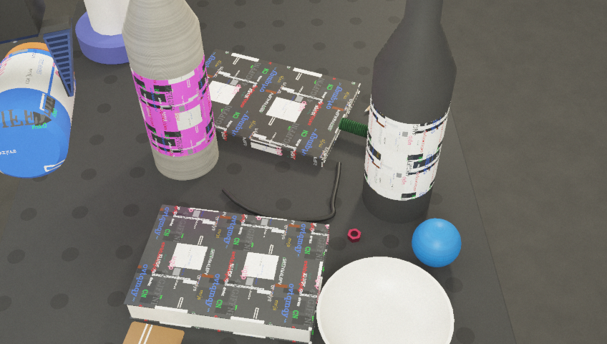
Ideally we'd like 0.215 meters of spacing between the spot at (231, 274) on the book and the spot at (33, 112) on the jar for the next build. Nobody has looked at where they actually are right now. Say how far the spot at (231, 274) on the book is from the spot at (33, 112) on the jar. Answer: Close to 0.237 meters.
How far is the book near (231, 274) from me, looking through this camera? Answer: I'd estimate 0.651 meters.
